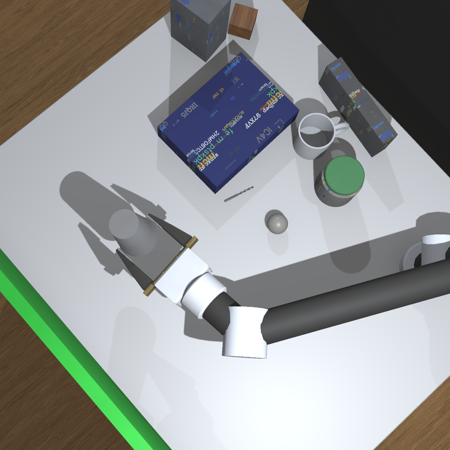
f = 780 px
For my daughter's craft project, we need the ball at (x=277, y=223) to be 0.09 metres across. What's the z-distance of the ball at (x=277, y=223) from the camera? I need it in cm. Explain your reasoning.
Actual span ≈ 3.9 cm
Opposite edges: (270, 230), (284, 216)
Apparent span = √((284 - 270)² + (230 - 216)²) = 20 px
Distance = focal length × actual span / apparent span = 780 × 3.9 / 20 = 152.1 cm
